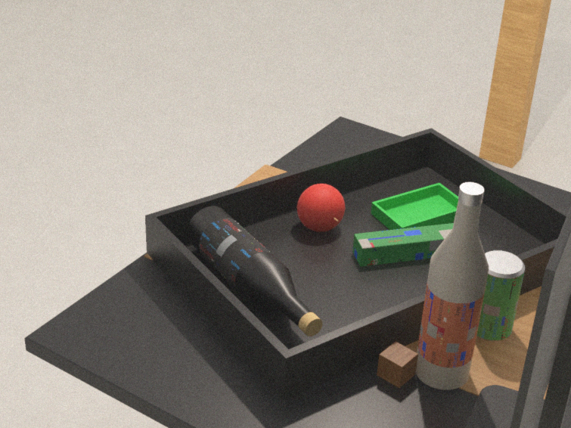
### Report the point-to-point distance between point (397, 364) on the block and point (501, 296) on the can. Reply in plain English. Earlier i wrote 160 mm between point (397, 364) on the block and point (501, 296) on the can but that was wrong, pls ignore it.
Close to 186 mm.

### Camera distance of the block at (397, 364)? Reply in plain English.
The block at (397, 364) sits about 1351 mm away.

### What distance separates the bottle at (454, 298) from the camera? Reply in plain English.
Depth: 1281 mm.

